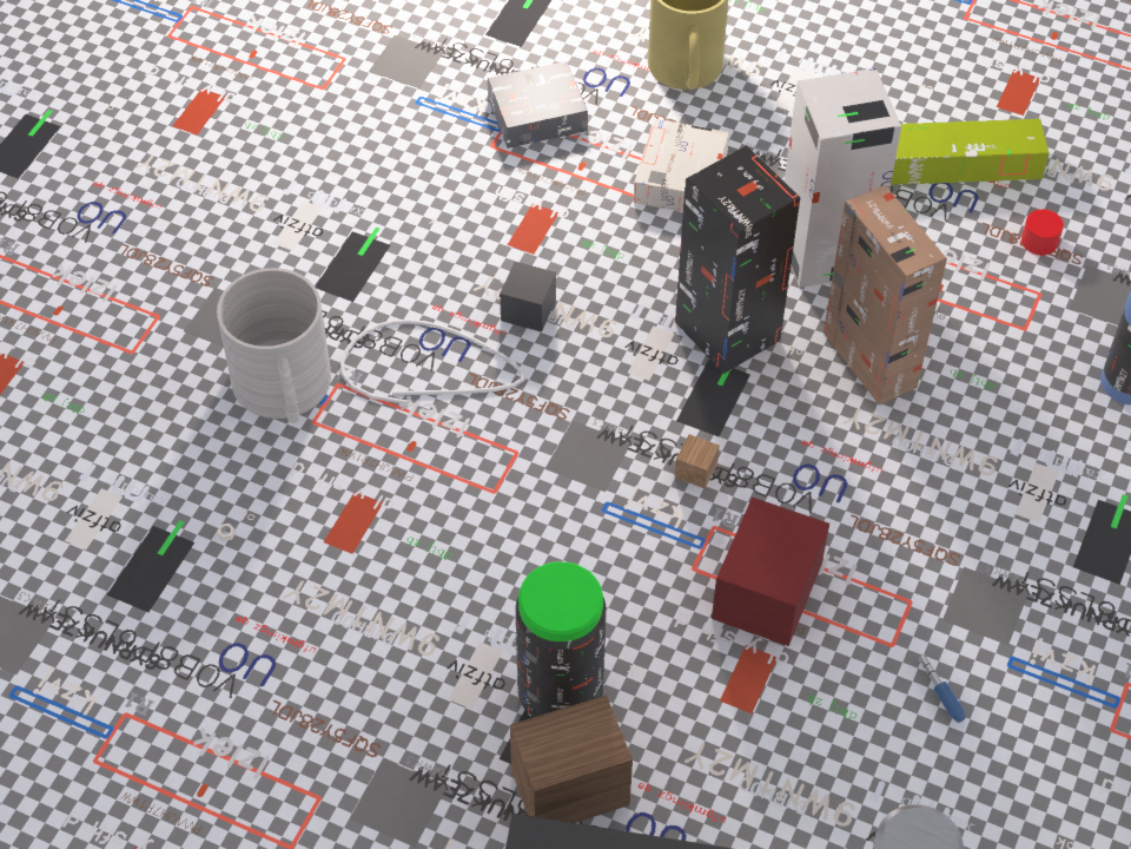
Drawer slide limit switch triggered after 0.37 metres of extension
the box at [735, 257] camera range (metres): 1.79
